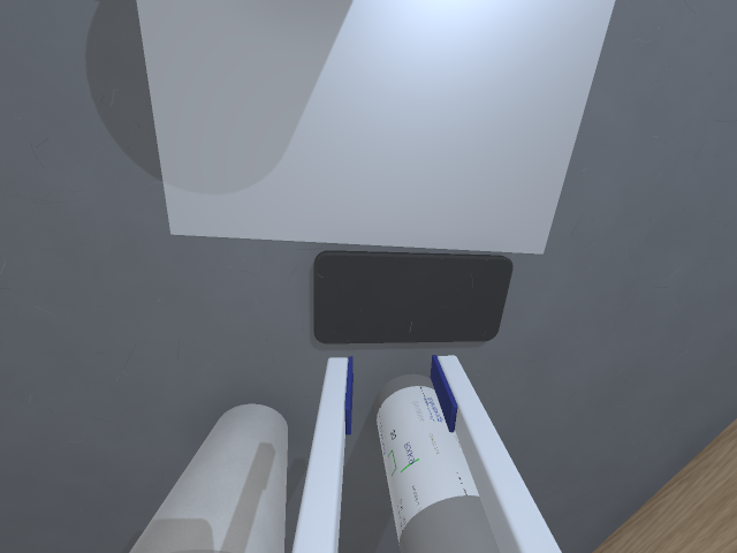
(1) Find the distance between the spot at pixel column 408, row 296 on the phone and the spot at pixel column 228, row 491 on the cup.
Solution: 0.159 m.
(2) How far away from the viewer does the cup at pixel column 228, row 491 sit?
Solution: 0.154 m.
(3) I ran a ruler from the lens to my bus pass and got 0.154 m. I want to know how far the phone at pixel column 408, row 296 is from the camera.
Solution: 0.203 m.
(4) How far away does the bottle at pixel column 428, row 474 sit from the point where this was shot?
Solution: 0.156 m.
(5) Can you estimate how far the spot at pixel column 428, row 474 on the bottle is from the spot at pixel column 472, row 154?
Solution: 0.2 m.
